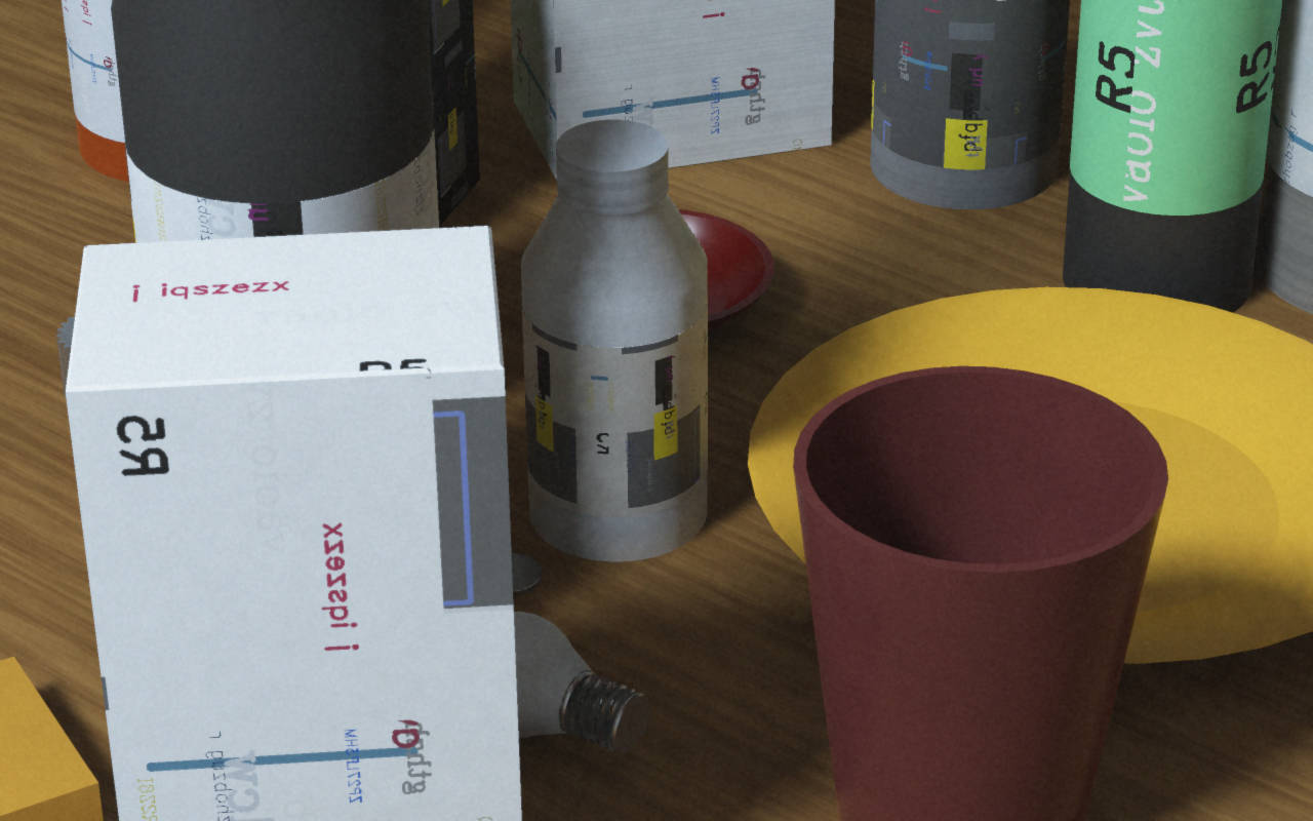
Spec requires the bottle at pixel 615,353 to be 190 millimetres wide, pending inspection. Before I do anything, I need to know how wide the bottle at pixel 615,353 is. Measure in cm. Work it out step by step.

Depth ≈ 87.5 cm
Endpoints: (523, 340), (707, 340)
Apparent span = 707 − 523 = 184 px
Focal length ≈ 3210 px
Physical span = depth × apparent span ÷ focal length = 87.5 × 184 ÷ 3210 = 5.0 cm
